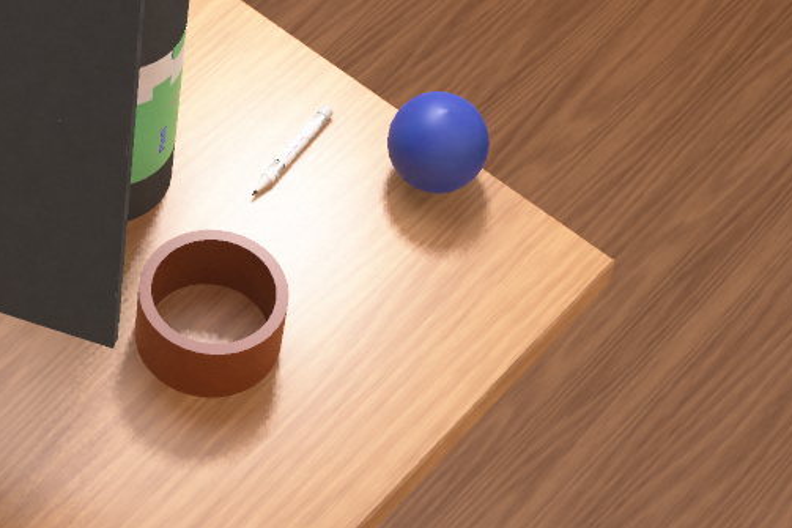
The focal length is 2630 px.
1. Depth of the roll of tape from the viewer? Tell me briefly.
The roll of tape sits about 1.64 metres away.
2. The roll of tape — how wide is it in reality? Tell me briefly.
It's about 0.09 metres across.
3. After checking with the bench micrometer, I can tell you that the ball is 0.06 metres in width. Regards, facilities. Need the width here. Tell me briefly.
0.06 metres, going by the figure you gave.
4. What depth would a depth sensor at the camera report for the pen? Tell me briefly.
1.61 metres.
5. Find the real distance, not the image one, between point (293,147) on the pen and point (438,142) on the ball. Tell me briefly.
0.1 metres
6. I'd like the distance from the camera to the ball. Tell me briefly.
The camera is 1.56 metres from the ball.
